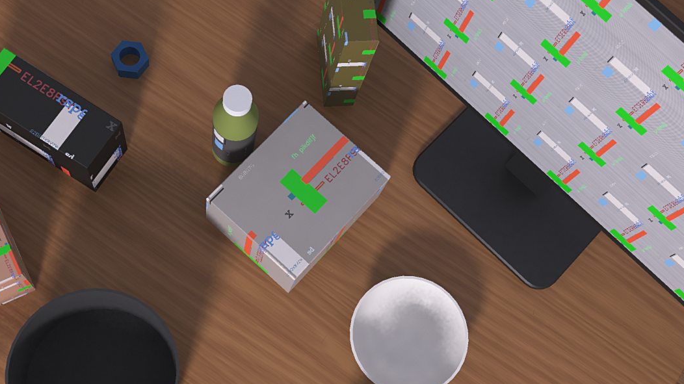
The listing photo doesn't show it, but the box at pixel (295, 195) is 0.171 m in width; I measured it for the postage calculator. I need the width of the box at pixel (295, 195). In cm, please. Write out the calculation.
Physical span = 17.1 cm (from the question)
So the width is 17.1 cm.
